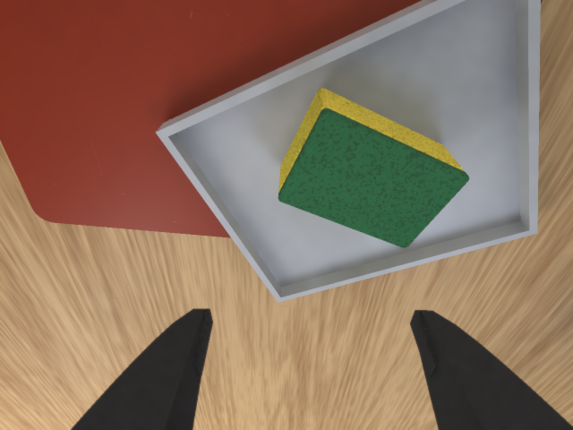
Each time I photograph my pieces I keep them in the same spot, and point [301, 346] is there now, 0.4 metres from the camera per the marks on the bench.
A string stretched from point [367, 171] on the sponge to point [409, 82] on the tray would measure 0.066 metres.
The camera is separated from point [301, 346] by 0.4 metres.
